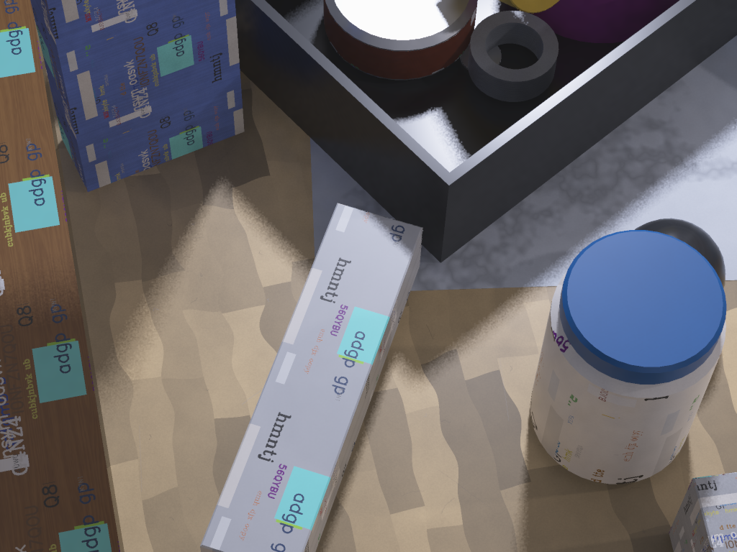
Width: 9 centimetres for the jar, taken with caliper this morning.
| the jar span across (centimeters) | 9 |
